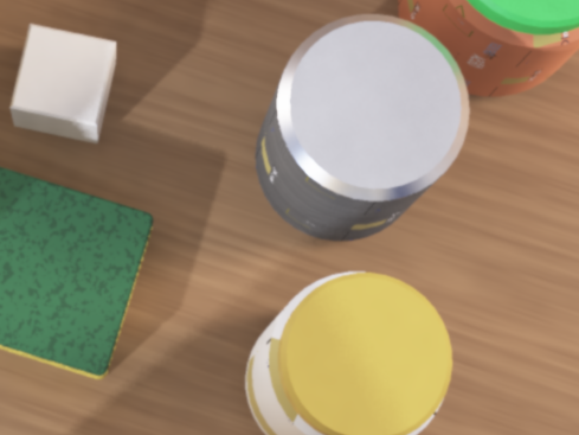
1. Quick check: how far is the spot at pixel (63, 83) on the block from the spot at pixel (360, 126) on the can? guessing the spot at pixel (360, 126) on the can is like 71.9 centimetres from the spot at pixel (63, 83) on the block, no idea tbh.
14 centimetres
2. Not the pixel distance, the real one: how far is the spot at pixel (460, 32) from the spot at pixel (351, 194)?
9.5 centimetres
